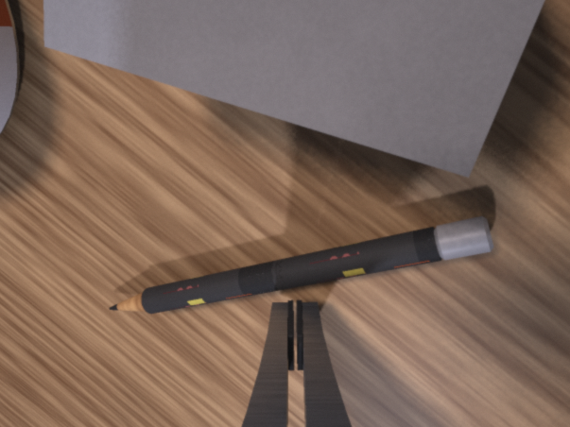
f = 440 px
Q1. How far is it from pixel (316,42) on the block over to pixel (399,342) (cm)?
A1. ~9.8 centimeters

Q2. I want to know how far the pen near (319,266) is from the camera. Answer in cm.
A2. ~12.3 centimeters

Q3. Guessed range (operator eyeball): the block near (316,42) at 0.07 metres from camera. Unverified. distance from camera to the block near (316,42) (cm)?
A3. ~6.8 centimeters

